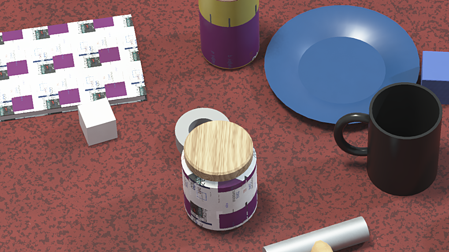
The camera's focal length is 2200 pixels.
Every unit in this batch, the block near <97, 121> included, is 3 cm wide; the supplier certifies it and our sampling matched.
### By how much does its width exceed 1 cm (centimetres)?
2

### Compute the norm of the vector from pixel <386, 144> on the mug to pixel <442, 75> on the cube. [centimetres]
12

